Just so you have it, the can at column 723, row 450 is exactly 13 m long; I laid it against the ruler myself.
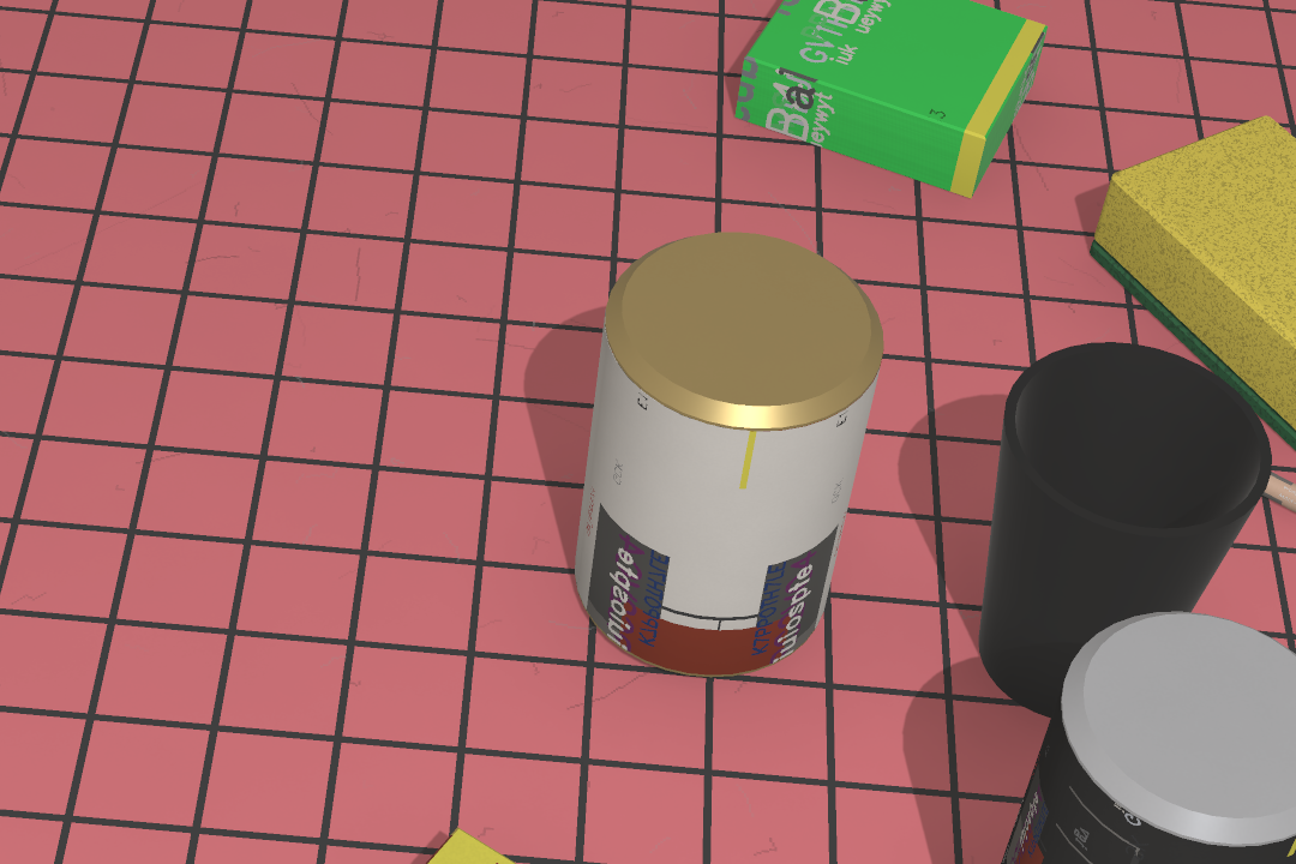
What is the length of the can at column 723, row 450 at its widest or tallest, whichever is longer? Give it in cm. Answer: 13 m can't be right. It looks like about 12.6 cm.
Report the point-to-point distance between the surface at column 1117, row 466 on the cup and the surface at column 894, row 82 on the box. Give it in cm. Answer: Around 20.4 cm.
